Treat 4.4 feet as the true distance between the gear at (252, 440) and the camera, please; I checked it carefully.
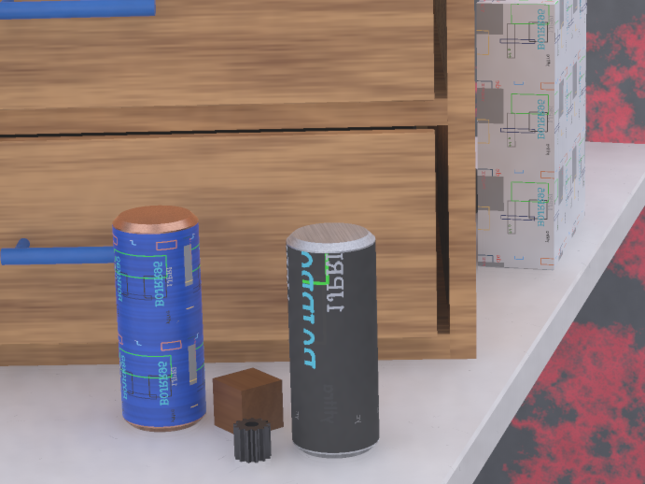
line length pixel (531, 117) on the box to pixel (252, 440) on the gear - 1.5 feet.
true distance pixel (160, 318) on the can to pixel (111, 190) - 0.5 feet.
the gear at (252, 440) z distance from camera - 4.4 feet.
